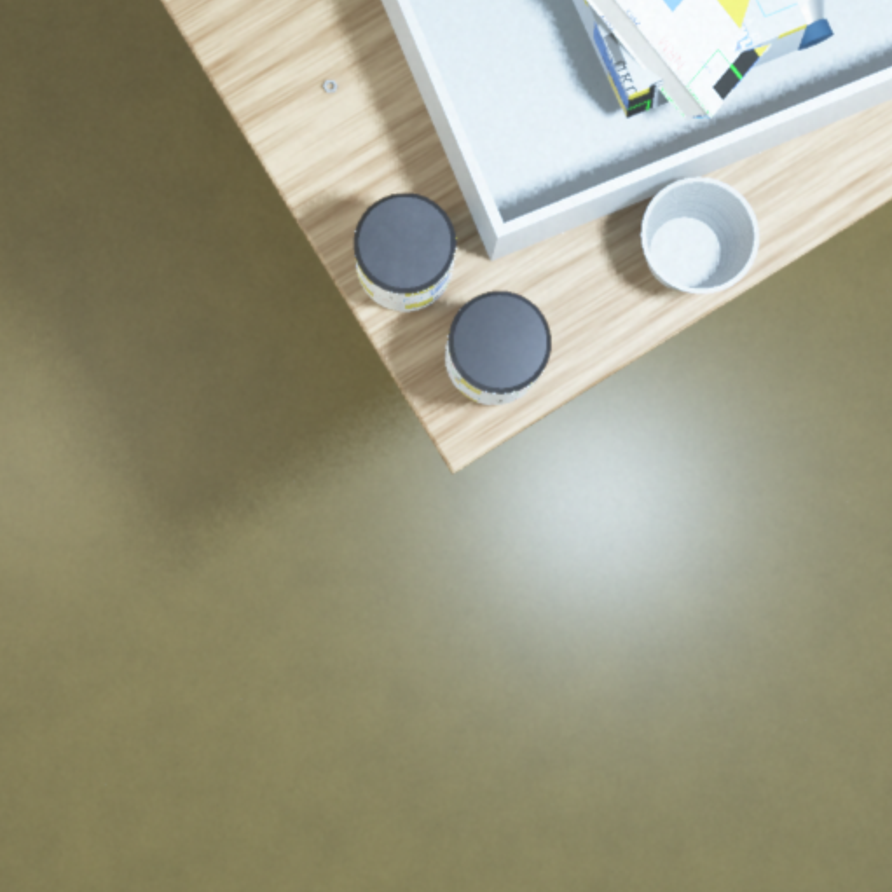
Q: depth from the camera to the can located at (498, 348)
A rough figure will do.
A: 1.5 meters
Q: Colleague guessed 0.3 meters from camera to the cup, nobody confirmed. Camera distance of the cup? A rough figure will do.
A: 1.6 meters
